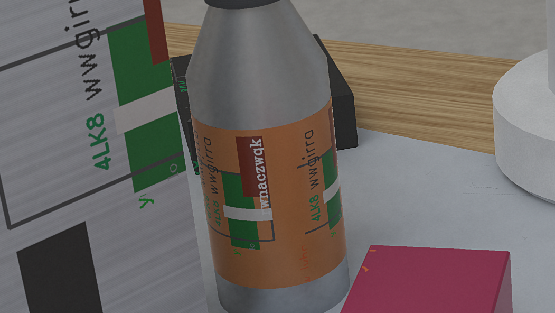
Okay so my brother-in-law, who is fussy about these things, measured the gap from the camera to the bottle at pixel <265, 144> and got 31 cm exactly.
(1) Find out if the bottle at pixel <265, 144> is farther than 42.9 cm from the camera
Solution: Nope.
